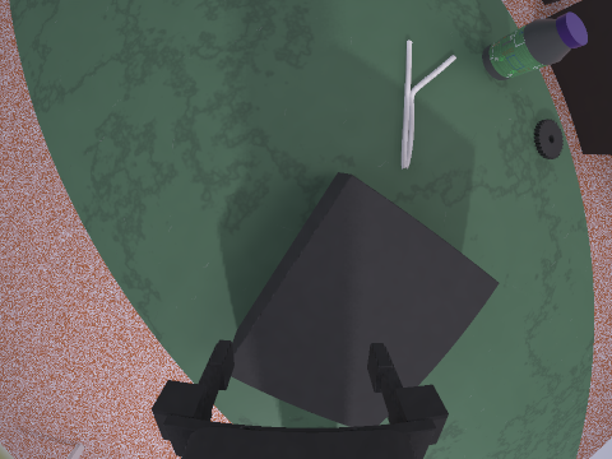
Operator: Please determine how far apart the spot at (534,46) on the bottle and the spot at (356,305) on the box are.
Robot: 278 mm
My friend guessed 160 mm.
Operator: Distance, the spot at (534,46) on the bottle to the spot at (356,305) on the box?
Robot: It's about 278 mm.
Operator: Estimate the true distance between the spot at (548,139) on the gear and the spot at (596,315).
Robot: 2048 mm
